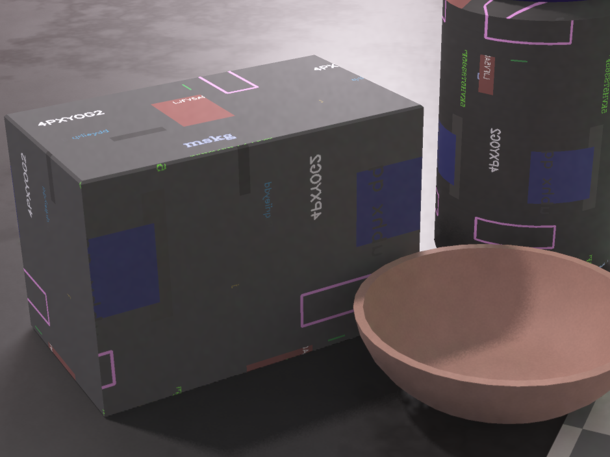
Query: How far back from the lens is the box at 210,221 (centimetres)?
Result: 37 centimeters
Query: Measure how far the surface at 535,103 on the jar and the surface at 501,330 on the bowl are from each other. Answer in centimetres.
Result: 7.8 centimeters
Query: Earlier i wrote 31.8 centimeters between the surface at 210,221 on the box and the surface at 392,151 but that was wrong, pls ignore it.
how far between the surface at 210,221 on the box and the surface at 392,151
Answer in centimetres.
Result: 6.7 centimeters
